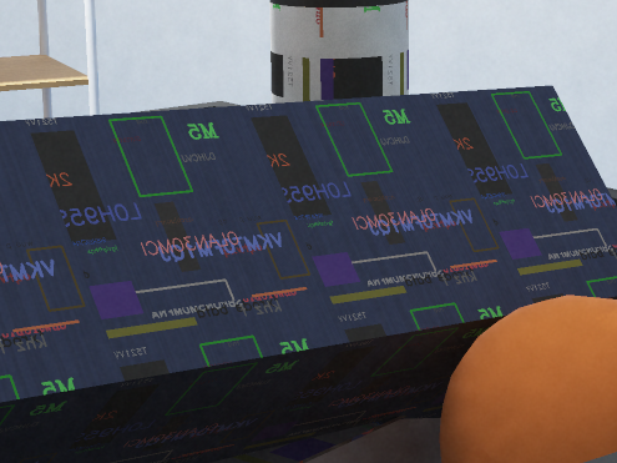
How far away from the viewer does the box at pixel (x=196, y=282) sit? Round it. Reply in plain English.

39cm.

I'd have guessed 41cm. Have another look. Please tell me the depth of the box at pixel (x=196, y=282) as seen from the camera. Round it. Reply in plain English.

I'd estimate 39cm.

